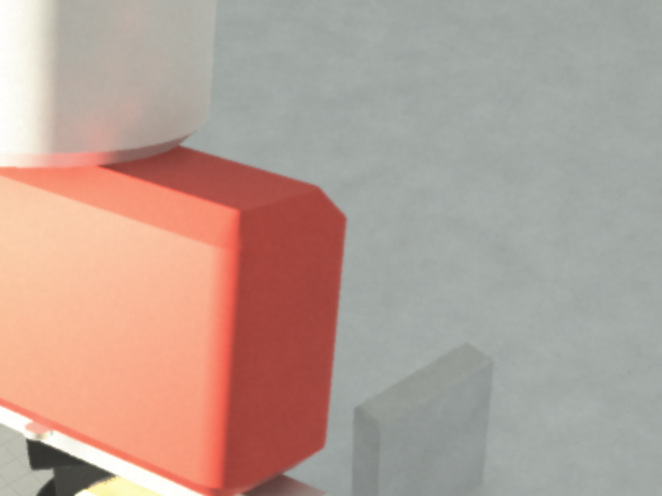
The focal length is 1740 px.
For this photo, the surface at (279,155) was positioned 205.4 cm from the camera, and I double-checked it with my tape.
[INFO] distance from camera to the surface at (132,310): 20.1 cm
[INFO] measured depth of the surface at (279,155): 205.4 cm
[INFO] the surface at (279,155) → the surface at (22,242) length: 184.7 cm
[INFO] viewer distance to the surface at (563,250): 191.7 cm
